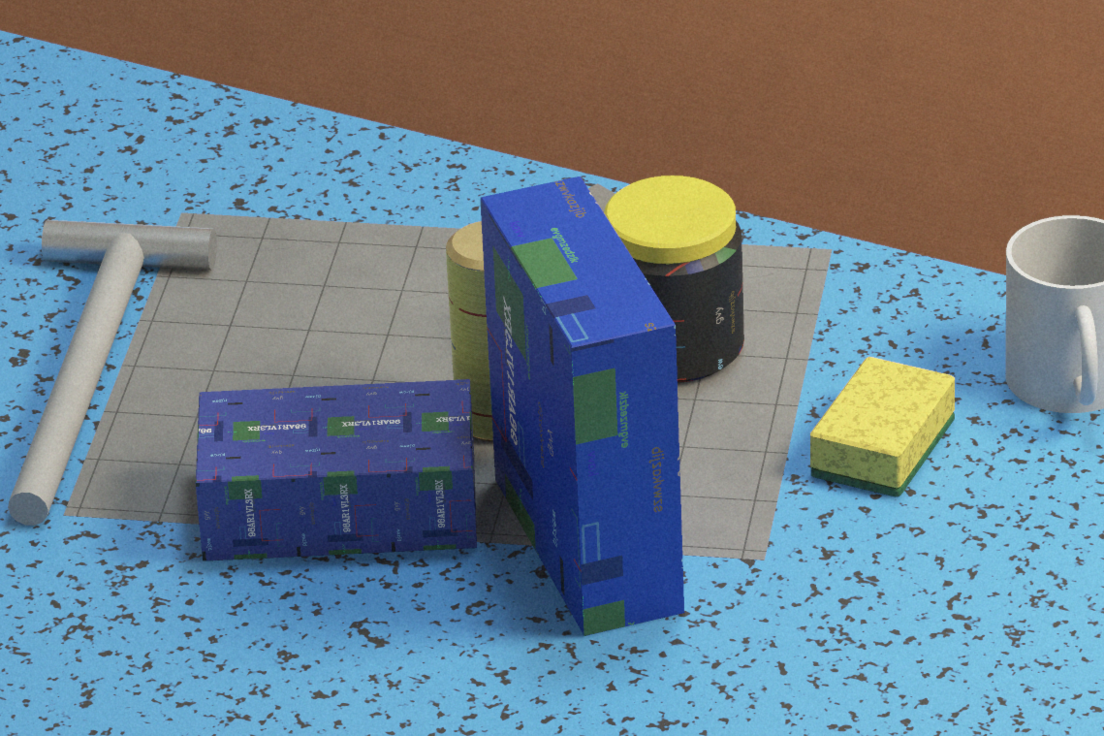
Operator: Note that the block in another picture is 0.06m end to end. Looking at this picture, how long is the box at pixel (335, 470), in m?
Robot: The overall length of the box at pixel (335, 470) works out to 0.17m.
